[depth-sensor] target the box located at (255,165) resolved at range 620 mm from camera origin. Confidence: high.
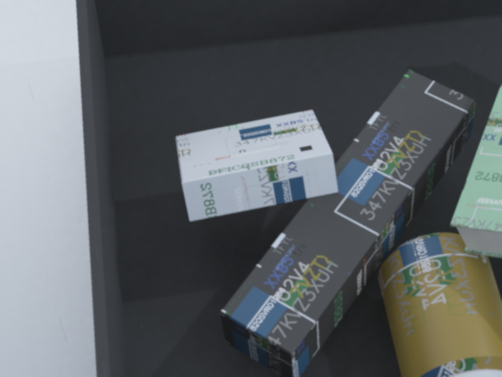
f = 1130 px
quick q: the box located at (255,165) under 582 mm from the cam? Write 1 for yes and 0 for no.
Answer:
0
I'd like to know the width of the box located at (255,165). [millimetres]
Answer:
Approx. 83 mm
